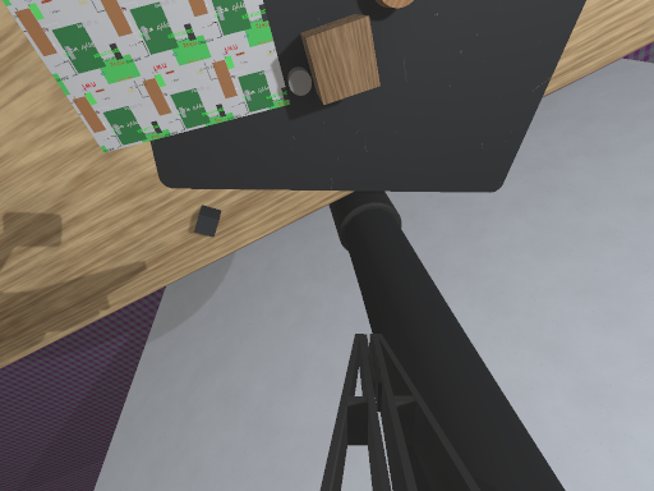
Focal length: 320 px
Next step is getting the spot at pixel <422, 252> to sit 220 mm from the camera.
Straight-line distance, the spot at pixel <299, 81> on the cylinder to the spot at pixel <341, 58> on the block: 54 mm.
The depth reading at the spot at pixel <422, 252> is 784 mm.
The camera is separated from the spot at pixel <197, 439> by 694 mm.
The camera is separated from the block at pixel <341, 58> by 280 mm.
